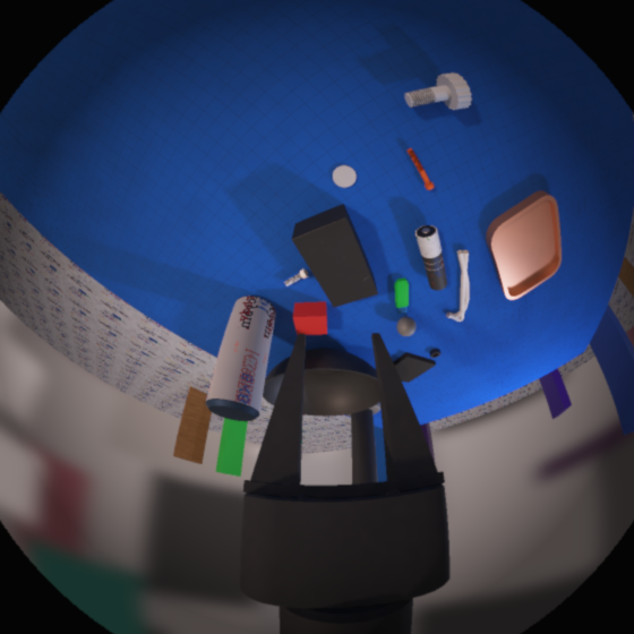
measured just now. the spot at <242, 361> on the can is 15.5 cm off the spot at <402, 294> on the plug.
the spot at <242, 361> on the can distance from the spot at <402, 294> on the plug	15.5 cm
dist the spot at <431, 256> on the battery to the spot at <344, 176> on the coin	9 cm
